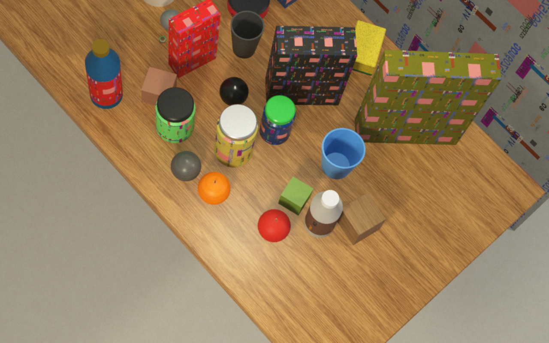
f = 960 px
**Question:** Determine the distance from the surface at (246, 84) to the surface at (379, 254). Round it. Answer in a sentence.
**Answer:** That's roughly 0.4 m.

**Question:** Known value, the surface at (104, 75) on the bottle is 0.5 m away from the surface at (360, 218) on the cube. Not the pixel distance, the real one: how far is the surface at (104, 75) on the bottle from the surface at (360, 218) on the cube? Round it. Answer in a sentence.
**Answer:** You said it's 0.5 m.

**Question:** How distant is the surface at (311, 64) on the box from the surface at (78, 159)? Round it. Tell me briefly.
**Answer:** 0.9 m

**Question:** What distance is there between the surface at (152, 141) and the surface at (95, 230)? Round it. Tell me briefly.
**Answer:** Straight line: 0.6 m.

